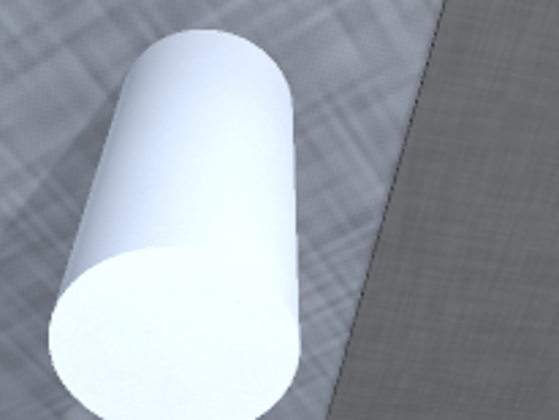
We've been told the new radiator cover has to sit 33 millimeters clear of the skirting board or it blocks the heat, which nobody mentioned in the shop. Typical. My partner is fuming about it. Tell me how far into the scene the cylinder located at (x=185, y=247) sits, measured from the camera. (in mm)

123 millimeters.

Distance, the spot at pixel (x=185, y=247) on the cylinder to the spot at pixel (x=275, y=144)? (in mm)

42 millimeters.

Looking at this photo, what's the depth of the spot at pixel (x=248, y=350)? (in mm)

132 millimeters.

